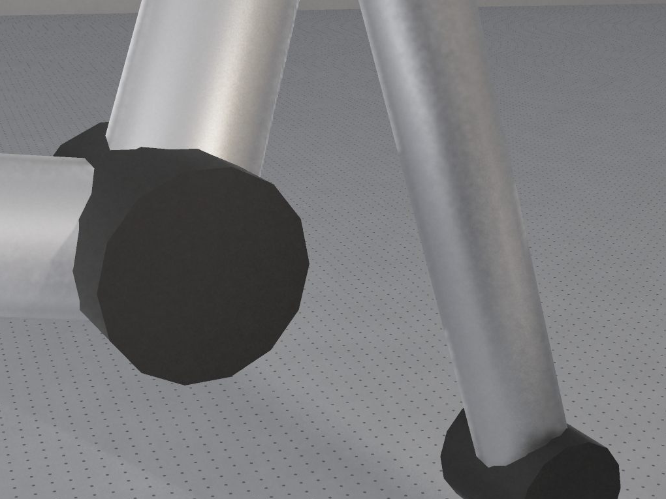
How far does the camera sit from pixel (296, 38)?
Around 98.8in.
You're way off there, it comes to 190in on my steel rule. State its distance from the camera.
The depth is 190in.
